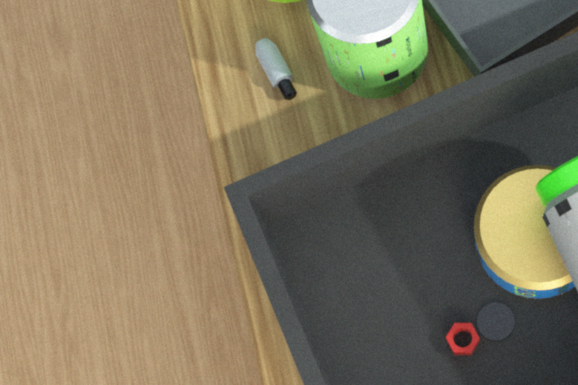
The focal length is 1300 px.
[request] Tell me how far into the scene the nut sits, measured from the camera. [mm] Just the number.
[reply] 854
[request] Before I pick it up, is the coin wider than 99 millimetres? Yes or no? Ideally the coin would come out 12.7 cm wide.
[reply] No.
